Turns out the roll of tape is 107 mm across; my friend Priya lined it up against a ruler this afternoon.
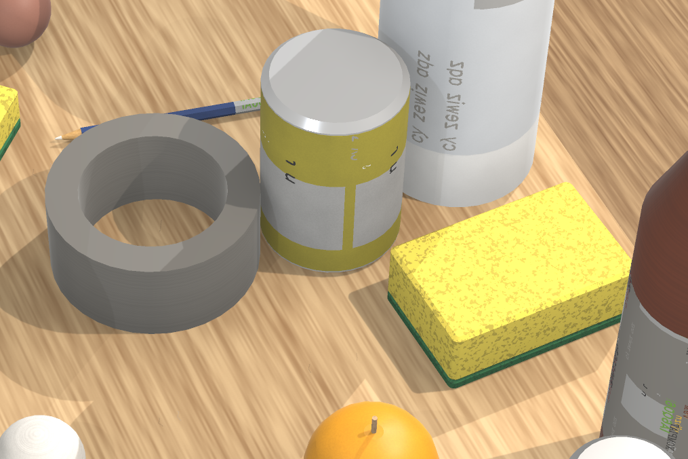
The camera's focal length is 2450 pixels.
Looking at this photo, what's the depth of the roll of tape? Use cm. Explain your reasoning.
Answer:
True size = 10.7 cm (given)
Edges: (47, 223), (259, 223)
Size in pixels = 259 - 47 = 212 px
Depth = focal length * true size / size in pixels = 2450 * 10.7 / 212 = 123.7 cm
